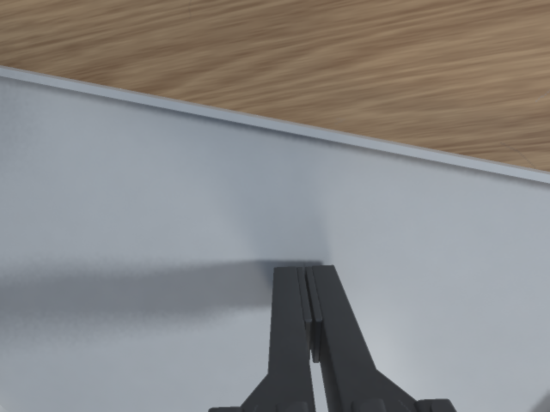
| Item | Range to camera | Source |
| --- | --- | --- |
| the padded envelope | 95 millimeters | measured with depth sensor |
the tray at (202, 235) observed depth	102 millimeters
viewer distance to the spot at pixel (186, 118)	85 millimeters
